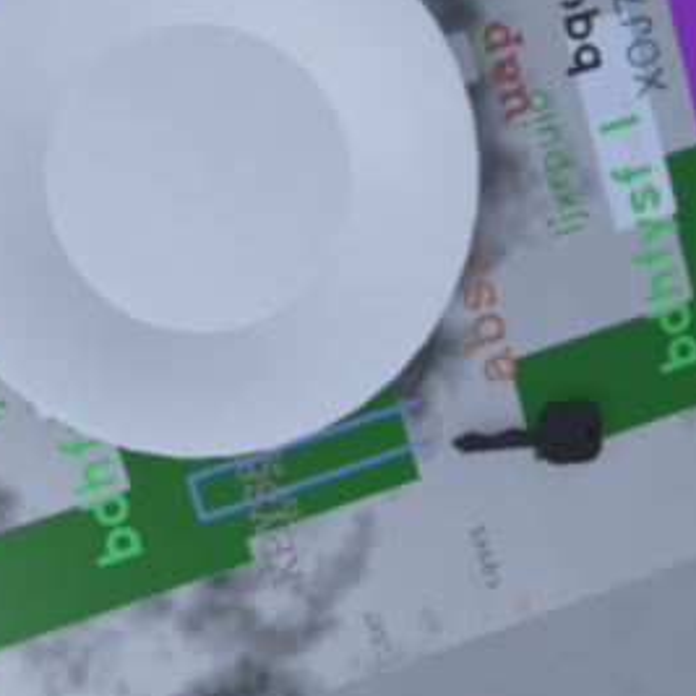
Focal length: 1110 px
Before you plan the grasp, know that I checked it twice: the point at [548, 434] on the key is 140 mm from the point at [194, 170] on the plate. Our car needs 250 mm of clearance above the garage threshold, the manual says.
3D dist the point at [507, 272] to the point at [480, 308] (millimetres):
14
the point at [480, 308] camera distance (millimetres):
354
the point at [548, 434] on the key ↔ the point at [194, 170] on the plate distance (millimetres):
140
